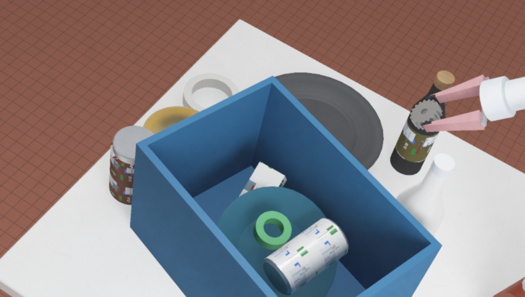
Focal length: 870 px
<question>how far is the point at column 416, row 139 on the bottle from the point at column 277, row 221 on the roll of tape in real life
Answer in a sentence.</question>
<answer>It's about 0.33m.</answer>
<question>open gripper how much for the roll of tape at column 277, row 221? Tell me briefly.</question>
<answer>About 0.05m across.</answer>
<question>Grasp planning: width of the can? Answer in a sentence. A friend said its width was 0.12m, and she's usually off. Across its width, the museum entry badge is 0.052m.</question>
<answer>I'd estimate 0.06m.</answer>
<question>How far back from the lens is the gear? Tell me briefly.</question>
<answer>Approximately 1.4m.</answer>
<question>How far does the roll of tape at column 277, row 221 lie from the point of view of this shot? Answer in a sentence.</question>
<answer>The roll of tape at column 277, row 221 sits about 1.32m away.</answer>
